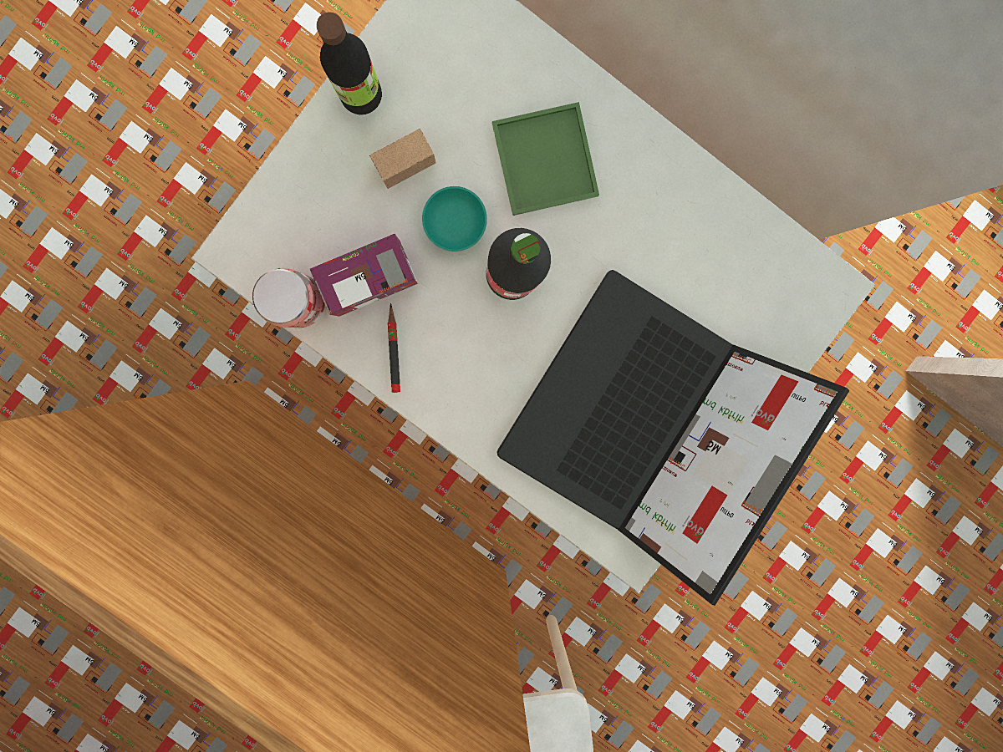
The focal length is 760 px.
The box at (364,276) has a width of 72 millimeters.
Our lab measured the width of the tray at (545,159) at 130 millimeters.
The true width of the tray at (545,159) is 130 millimeters.
